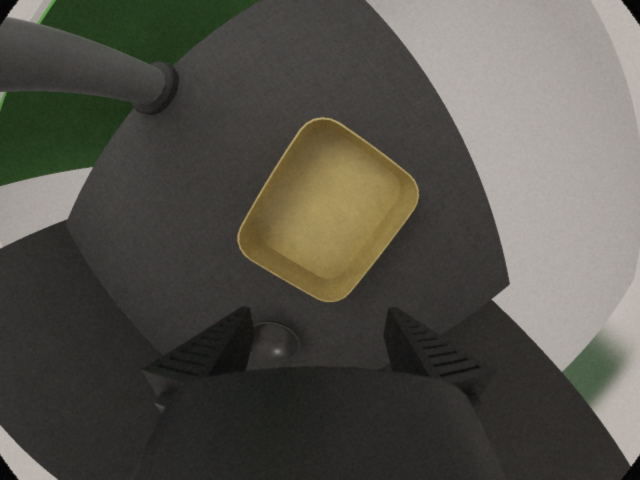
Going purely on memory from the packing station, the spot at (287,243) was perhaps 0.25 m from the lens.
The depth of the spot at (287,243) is 0.35 m.
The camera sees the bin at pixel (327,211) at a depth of 0.34 m.
